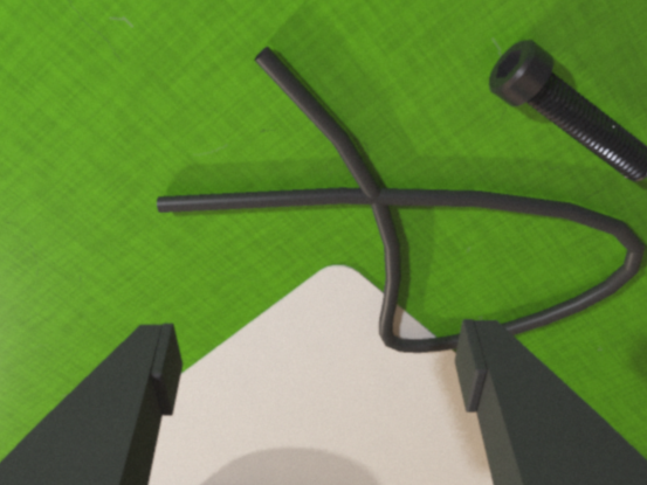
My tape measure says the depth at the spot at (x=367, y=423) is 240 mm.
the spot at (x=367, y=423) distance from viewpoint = 240 mm
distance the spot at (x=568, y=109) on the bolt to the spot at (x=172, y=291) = 129 mm
